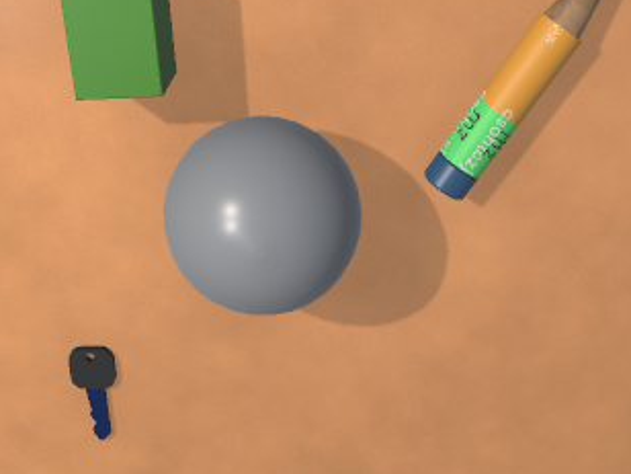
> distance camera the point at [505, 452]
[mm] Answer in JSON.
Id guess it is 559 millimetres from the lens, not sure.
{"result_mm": 428}
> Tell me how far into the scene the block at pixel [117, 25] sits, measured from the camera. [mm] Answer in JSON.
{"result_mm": 325}
